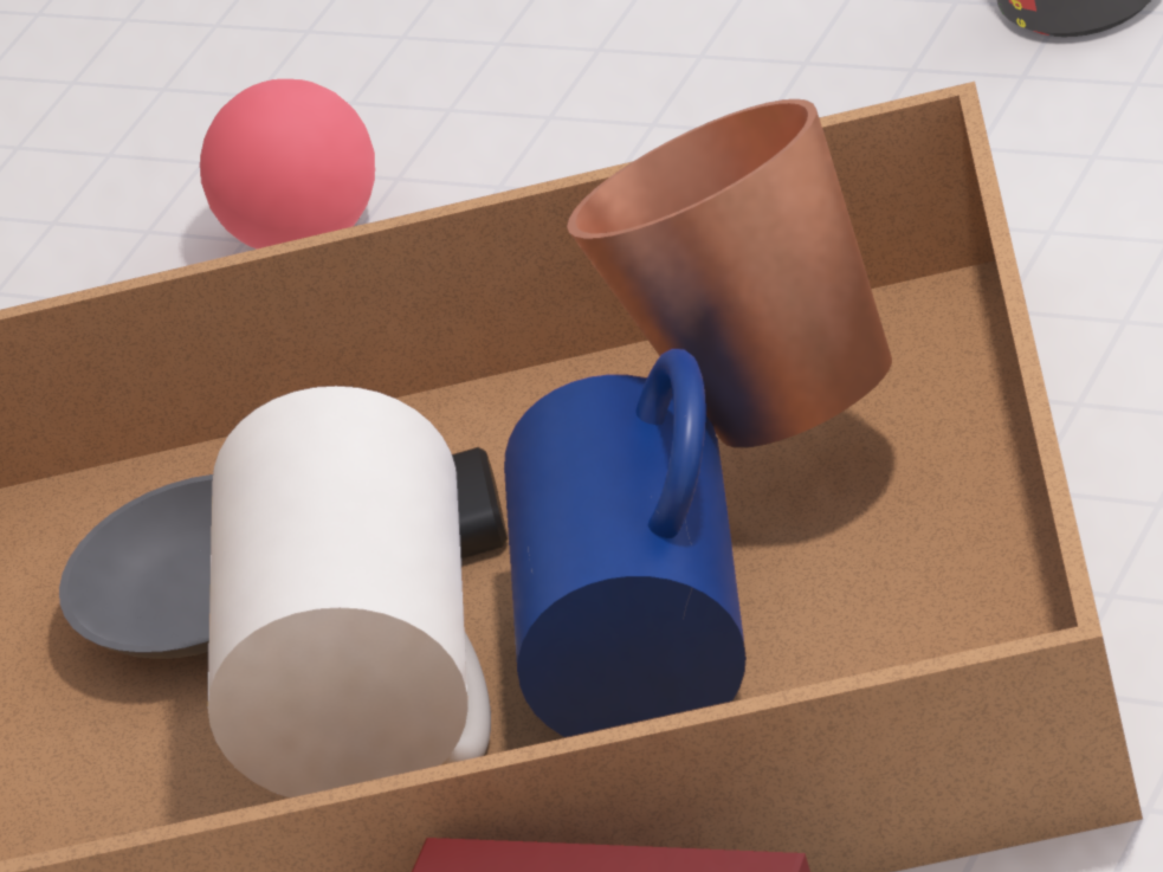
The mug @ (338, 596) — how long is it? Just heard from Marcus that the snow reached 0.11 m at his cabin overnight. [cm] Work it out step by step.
Depth ≈ 137.7 cm
Edge pixels: (302, 391), (359, 782)
Size in the image = √((359 − 302)² + (782 − 391)²) = 395 px
Focal length ≈ 4370 px
True size = depth × size in the image ÷ focal length = 137.7 × 395 ÷ 4370 = 12.4 cm
